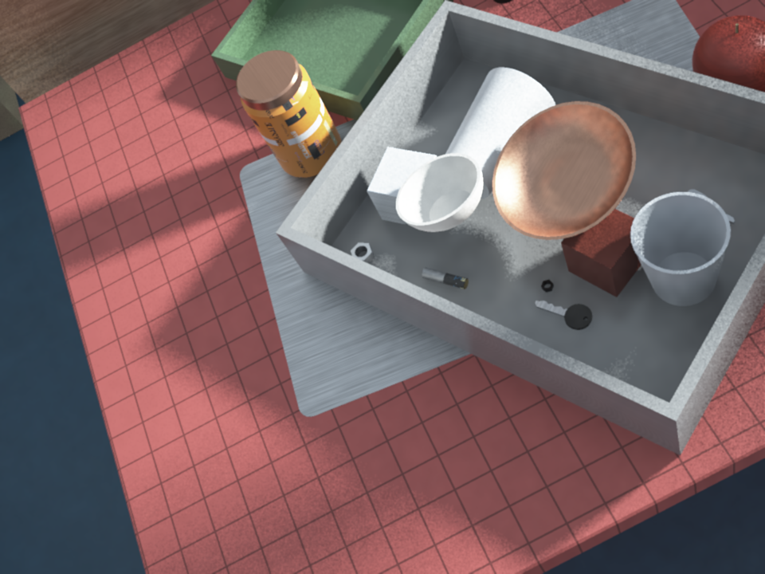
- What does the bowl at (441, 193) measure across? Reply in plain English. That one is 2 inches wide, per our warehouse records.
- In reality, the bowl at (441, 193) is 2 inches wide.
